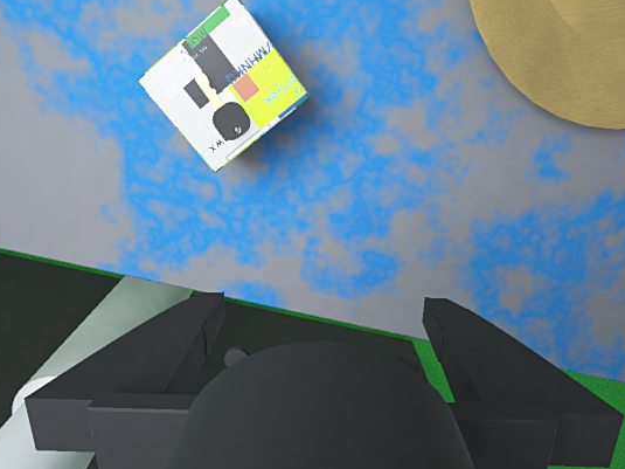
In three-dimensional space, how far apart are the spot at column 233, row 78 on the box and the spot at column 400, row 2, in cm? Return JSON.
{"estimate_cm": 13.7}
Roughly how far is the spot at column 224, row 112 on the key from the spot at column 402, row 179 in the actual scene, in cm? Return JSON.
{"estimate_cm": 15.2}
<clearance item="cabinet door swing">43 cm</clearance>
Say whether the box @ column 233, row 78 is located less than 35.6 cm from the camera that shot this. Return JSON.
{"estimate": true}
